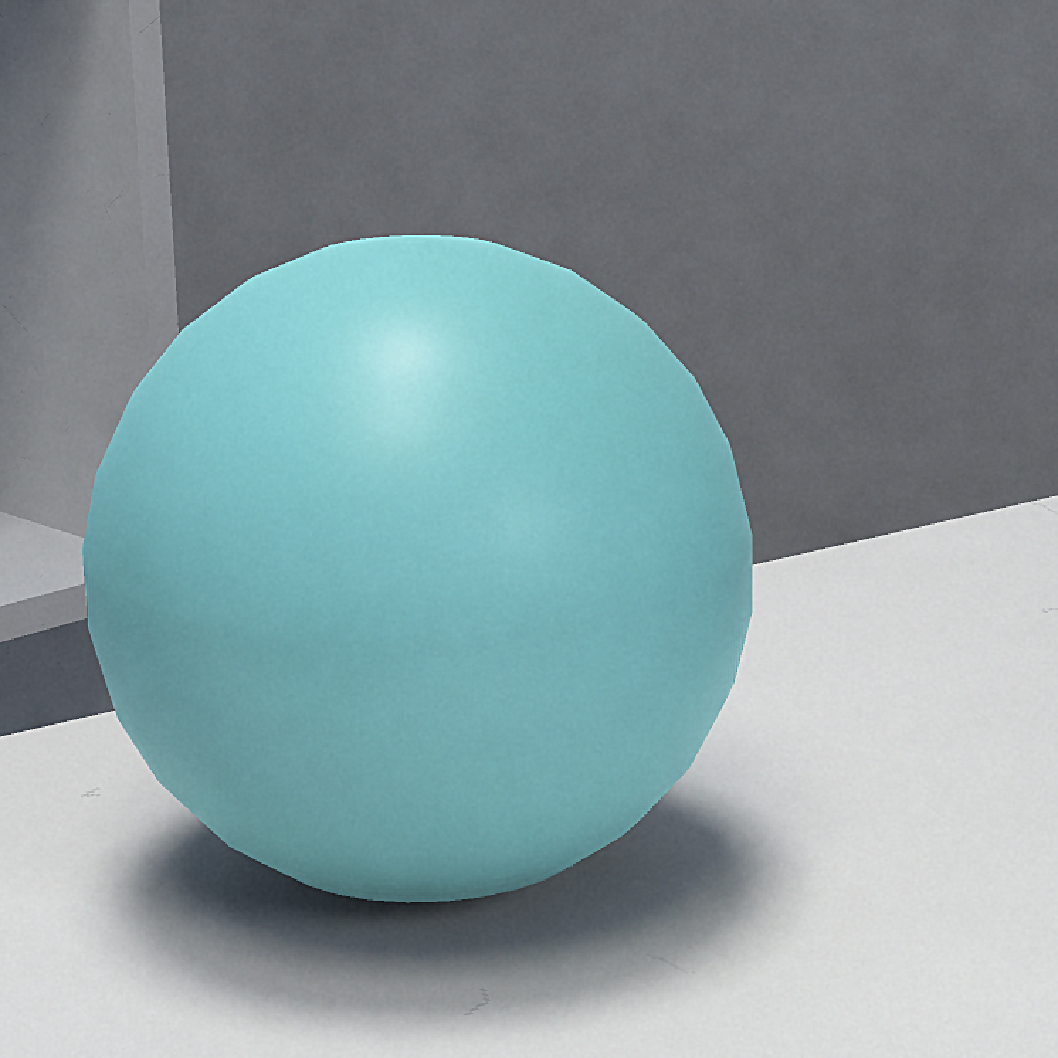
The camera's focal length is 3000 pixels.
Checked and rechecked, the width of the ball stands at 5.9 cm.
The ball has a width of 5.9 cm.
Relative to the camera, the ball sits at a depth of 24.7 cm.
